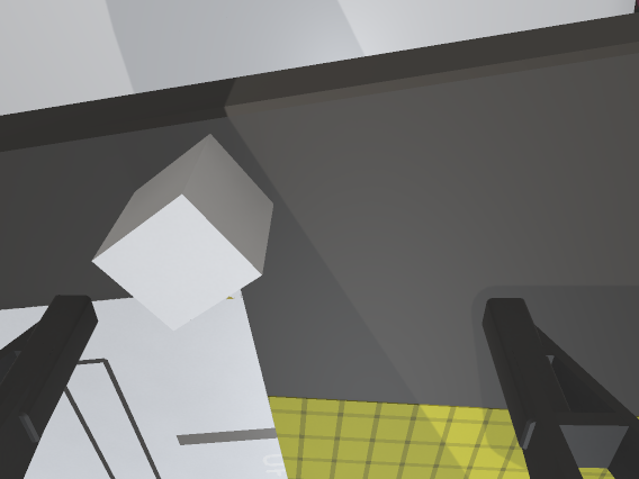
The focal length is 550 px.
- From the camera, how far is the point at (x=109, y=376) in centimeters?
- 18.2 cm
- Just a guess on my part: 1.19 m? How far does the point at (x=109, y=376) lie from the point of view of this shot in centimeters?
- 18.2 cm
